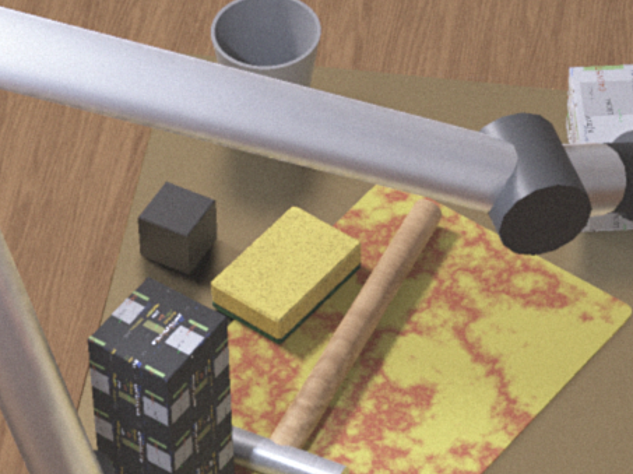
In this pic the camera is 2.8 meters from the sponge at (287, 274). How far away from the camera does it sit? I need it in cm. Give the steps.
Depth ≈ 280.0 cm (given)
So the depth is 280.0 cm.
